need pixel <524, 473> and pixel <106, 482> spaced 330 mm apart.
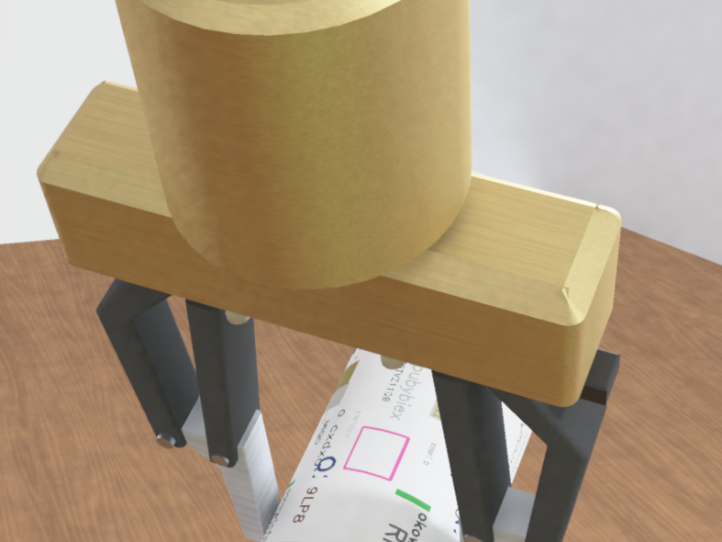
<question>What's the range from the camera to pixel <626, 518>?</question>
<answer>roughly 2684 mm</answer>
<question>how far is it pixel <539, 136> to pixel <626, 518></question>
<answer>roughly 1993 mm</answer>
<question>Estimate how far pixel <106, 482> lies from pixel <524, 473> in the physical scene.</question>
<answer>roughly 767 mm</answer>
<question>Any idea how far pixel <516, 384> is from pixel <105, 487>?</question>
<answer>roughly 2557 mm</answer>
